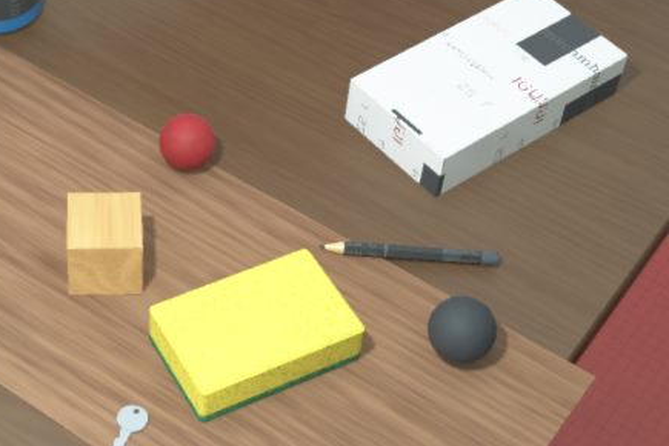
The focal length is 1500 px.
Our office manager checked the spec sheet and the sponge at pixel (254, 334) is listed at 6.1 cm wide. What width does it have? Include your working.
Real size = 6.1 cm (from the question)
Answer: 6.1 cm
